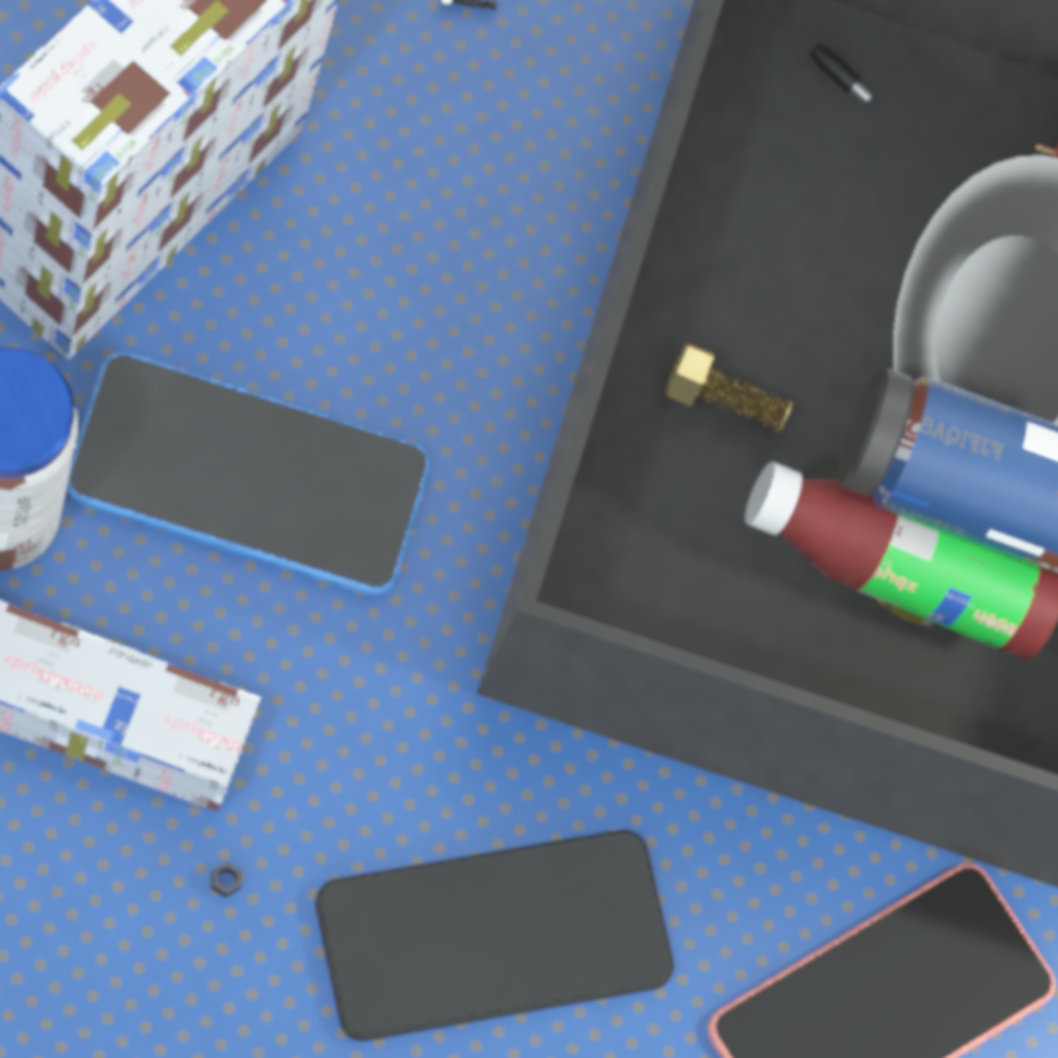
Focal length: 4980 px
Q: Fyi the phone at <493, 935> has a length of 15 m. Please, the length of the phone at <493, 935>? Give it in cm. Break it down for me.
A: 15 m can't be right, so I'll go by the picture.
Distance from the camera ≈ 221.7 cm
Endpoints: (329, 963), (659, 904)
Size in the image = √((659 − 329)² + (963 − 904)²) = 335 px
True size = distance from the camera × size in the image / focal length = 221.7 × 335 / 4980 = 14.9 cm
